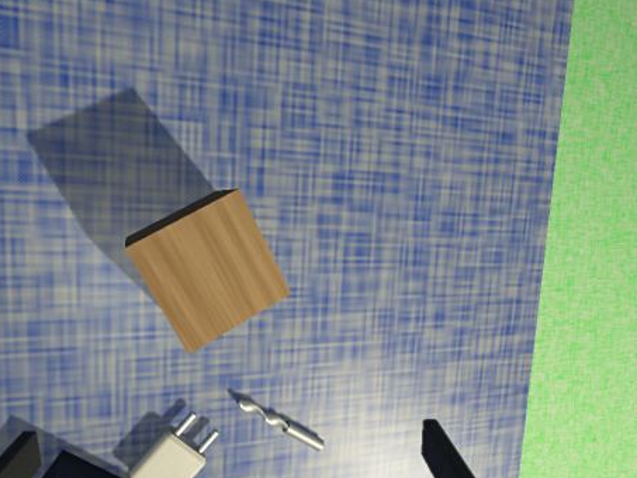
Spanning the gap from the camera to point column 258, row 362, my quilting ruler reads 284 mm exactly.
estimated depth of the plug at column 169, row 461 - 252 mm
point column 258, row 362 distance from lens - 284 mm
